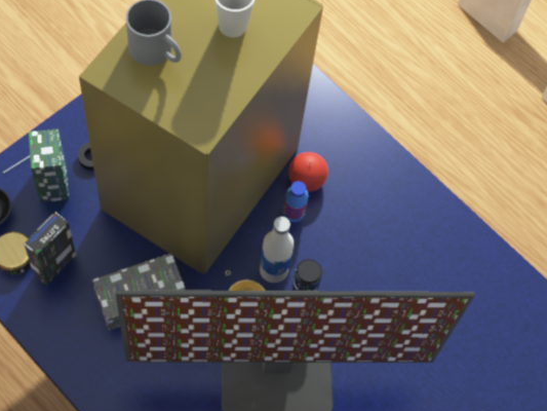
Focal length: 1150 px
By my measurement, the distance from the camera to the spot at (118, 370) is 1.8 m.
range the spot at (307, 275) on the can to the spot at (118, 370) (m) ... 0.33
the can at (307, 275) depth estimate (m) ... 1.78
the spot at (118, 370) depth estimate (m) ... 1.8
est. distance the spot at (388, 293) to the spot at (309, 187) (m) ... 0.47
